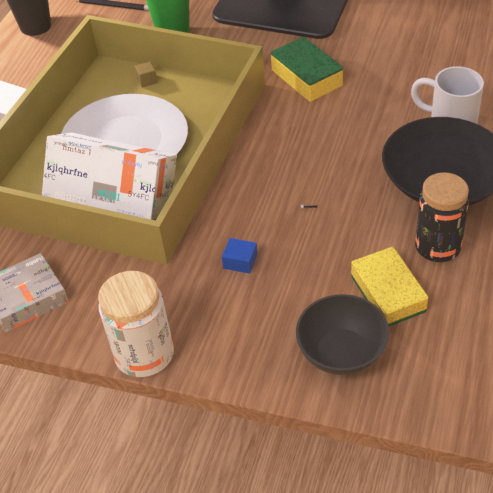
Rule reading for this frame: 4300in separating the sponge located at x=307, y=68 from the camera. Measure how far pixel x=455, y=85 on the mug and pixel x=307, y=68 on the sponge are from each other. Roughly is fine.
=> About 9in
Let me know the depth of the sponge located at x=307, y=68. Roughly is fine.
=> I think there's been a mix-up: it looks like 56in, not 4300in.
